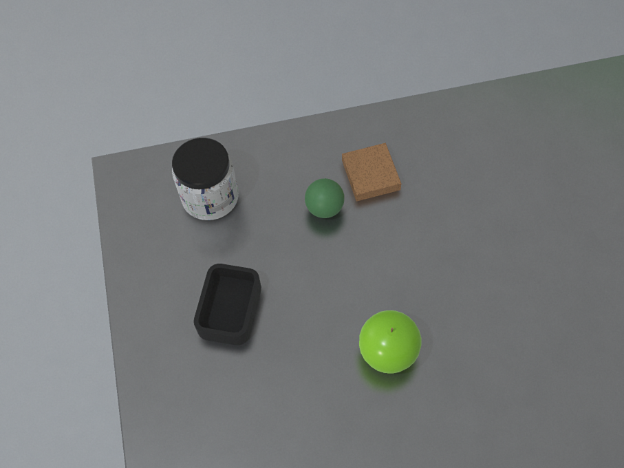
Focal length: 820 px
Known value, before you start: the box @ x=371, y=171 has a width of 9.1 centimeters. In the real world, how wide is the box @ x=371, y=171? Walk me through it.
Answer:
Real size ≈ 9.1 cm (given)
There's nothing to calculate: the width is 9.1 cm.
